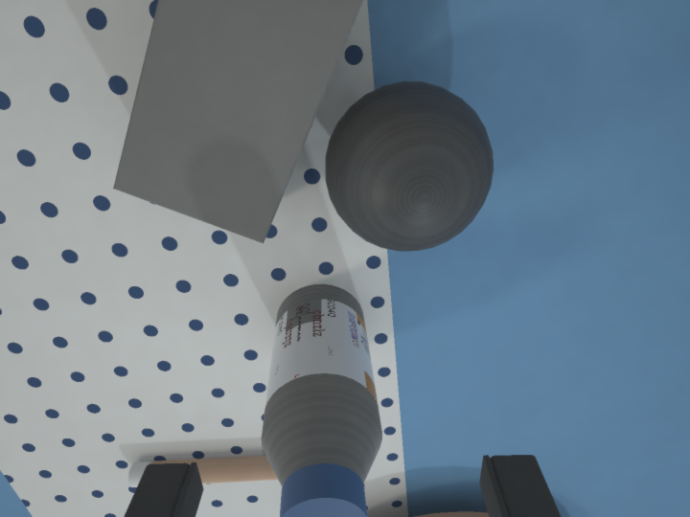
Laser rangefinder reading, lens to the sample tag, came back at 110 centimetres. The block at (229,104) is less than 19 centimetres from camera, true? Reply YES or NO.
YES
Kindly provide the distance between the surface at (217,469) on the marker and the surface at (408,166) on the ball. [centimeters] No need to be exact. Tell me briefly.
The distance is about 24 centimetres.
